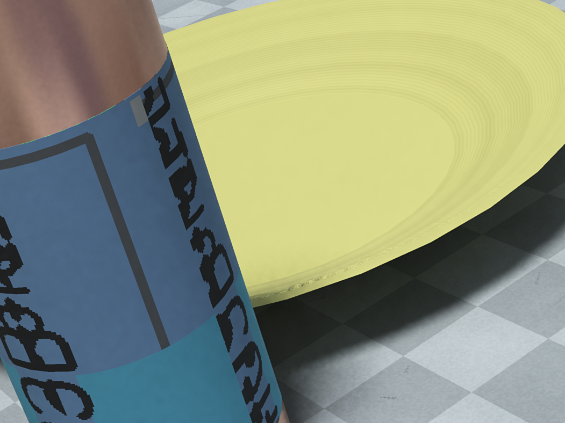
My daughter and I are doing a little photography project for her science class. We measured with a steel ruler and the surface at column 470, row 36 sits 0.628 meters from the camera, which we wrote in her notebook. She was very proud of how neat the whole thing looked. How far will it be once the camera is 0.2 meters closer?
0.428 meters
